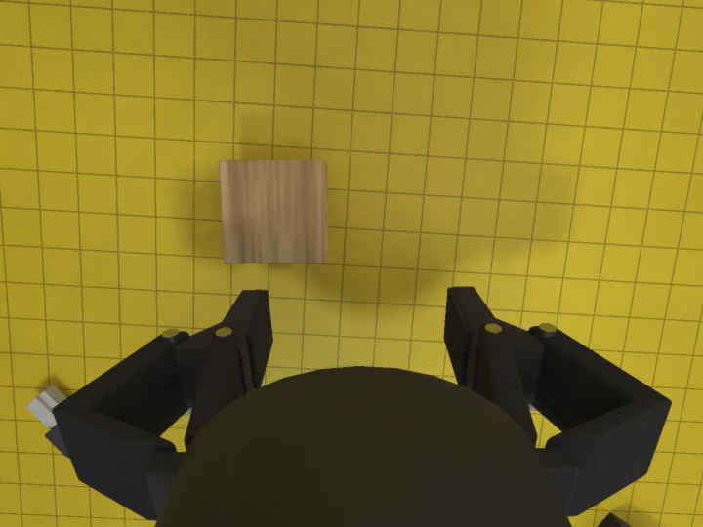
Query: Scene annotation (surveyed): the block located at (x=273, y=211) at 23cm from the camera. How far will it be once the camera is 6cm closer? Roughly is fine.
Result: 17cm.
